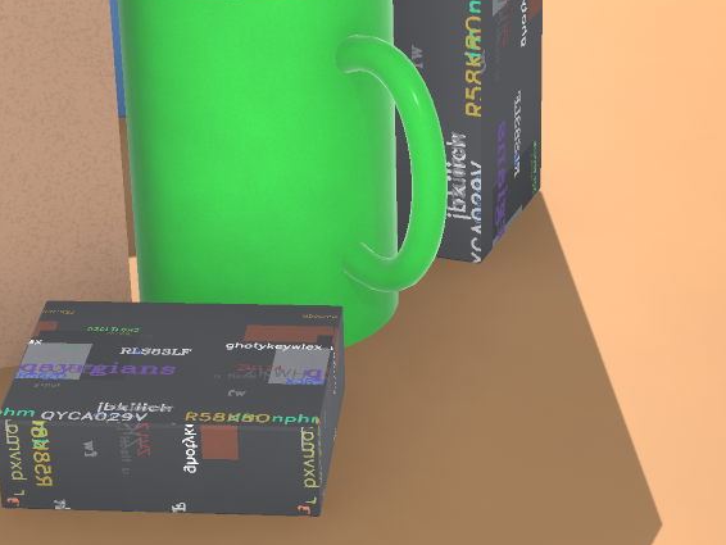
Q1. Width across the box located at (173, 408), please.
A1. approximately 92 mm

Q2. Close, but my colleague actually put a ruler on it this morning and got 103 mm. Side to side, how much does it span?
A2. 103 mm

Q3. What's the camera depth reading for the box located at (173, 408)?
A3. approximately 755 mm

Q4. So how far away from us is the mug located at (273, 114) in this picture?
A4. approximately 802 mm

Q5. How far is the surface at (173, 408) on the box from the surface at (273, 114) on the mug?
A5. approximately 107 mm

